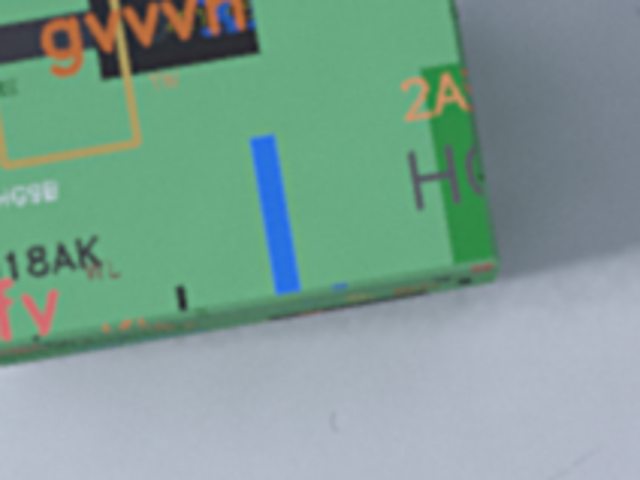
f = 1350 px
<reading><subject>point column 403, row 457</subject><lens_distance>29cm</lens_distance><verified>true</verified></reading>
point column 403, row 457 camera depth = 29cm
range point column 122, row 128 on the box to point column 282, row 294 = 4cm
